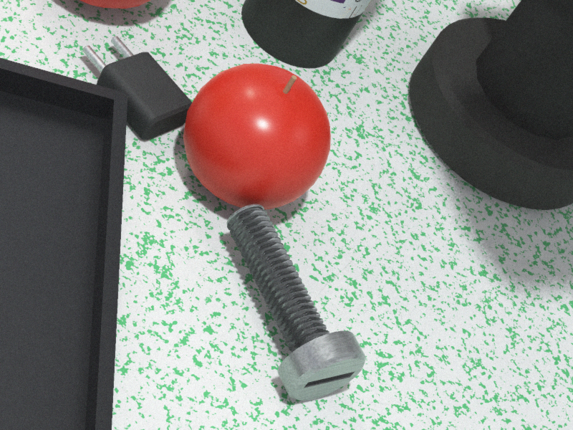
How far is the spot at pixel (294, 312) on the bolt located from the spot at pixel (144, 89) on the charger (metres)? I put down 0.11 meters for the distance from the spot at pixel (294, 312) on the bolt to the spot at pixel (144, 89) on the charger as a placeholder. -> 0.14
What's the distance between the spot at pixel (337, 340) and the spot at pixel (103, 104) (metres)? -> 0.166
